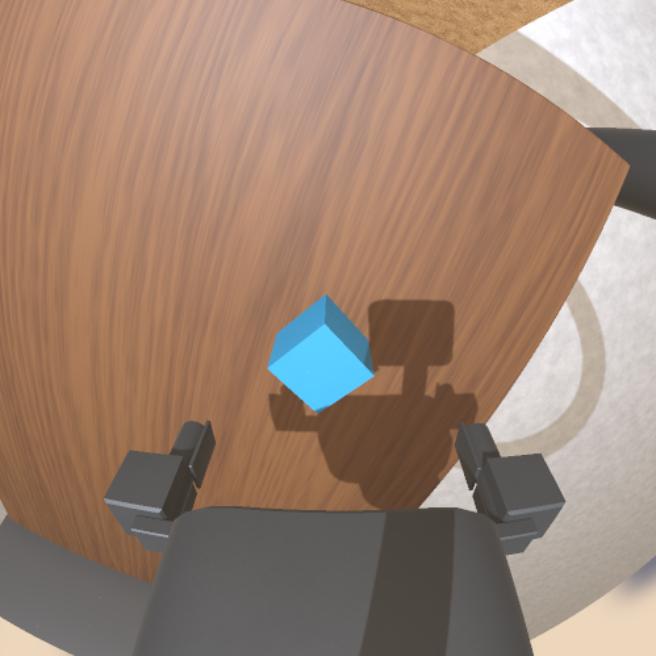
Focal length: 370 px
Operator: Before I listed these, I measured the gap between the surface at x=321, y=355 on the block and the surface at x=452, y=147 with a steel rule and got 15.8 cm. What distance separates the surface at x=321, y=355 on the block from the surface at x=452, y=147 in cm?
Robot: 15.8 cm.
